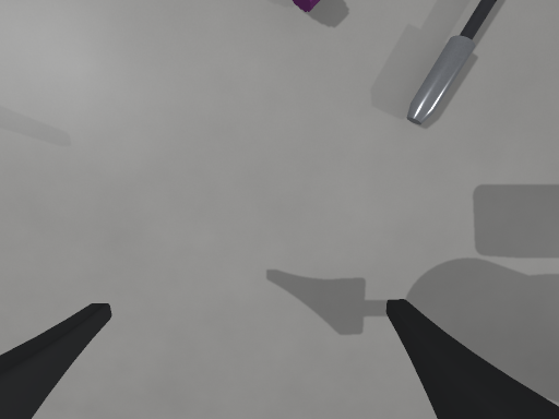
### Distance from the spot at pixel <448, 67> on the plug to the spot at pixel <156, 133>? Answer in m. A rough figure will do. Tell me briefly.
Around 0.15 m.

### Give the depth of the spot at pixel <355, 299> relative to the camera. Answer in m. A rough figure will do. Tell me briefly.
It's roughly 0.18 m from the lens.

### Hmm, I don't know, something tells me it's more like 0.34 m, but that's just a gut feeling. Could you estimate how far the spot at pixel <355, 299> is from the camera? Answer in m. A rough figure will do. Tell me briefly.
Approximately 0.18 m.

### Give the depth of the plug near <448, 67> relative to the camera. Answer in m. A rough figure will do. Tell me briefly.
Approximately 0.13 m.

